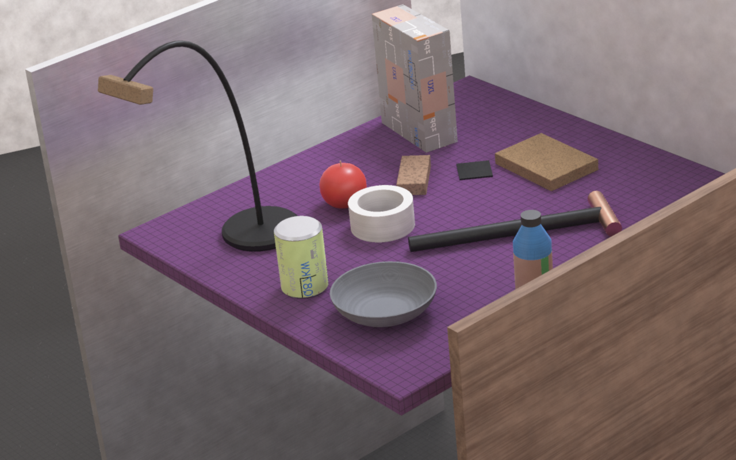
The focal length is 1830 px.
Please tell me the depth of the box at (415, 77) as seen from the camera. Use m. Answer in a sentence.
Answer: I'd estimate 3.17 meters.
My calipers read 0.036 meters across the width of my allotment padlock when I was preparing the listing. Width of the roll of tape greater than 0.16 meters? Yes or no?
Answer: No.
